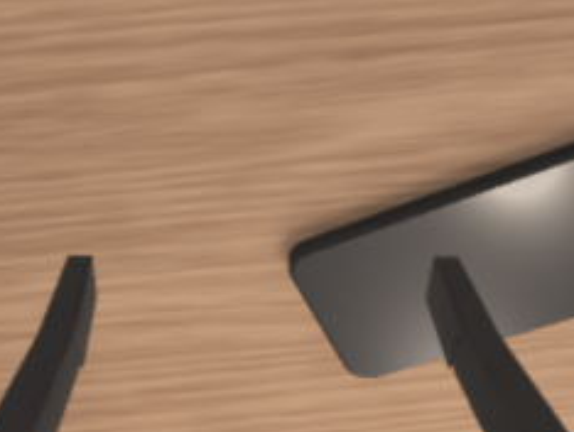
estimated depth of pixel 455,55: 9.5 in
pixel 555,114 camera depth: 10.1 in
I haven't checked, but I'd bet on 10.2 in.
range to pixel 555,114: 10.1 in
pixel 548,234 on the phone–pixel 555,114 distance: 1.8 in
